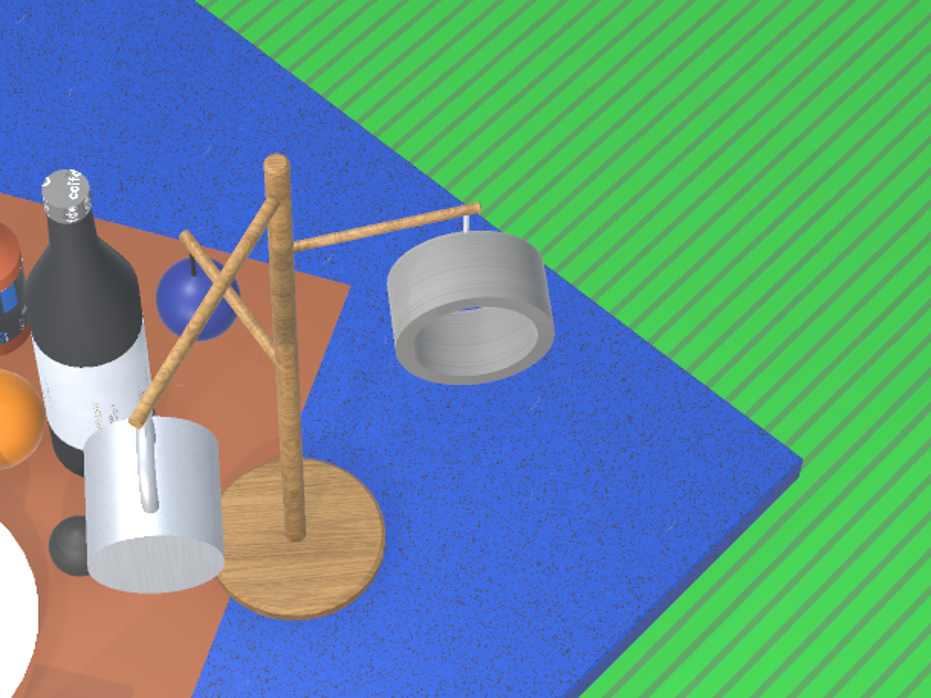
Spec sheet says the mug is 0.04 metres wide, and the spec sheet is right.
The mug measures 0.04 metres across.
